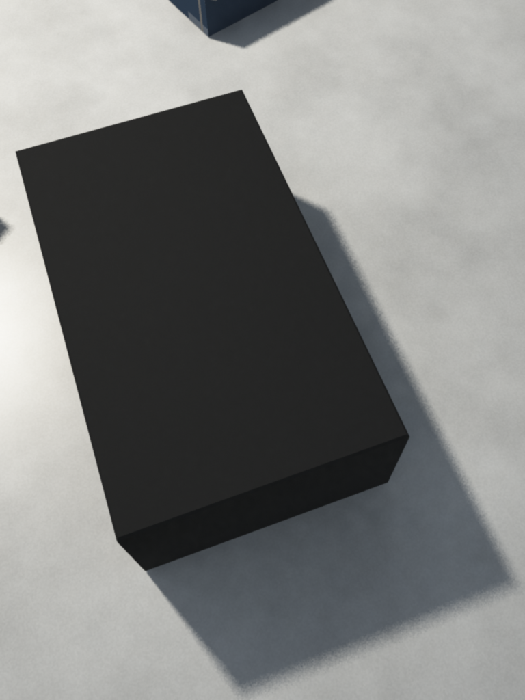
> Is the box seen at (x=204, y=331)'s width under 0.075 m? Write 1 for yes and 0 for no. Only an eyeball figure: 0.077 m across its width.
0
